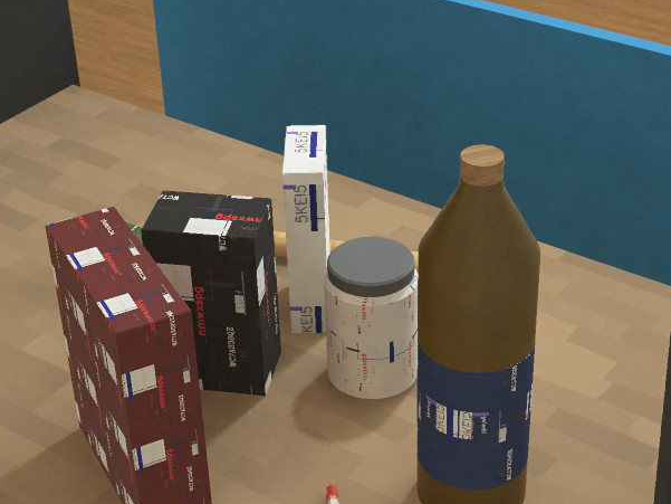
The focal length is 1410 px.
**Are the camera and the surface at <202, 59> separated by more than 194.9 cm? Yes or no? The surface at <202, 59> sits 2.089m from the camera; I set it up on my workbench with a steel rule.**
yes

